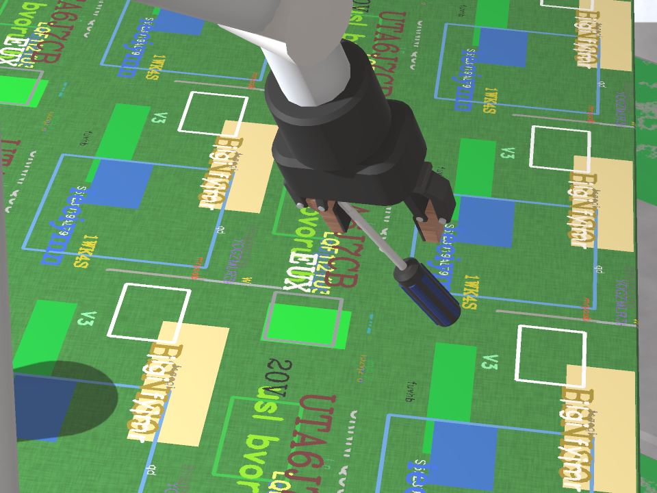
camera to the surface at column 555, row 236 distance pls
1.769 metres
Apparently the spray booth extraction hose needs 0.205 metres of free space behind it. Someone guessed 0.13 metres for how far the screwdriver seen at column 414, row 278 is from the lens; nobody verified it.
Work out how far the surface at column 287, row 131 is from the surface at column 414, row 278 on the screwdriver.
0.197 metres
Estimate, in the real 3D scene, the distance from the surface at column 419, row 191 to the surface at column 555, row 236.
0.502 metres
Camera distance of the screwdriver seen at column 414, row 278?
1.39 metres
